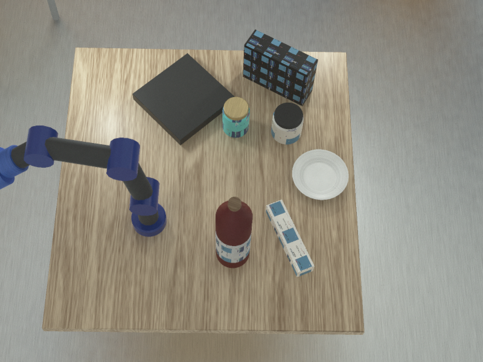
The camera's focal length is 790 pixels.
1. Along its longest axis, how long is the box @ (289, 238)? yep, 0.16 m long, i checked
0.16 m
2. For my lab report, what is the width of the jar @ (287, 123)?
0.06 m
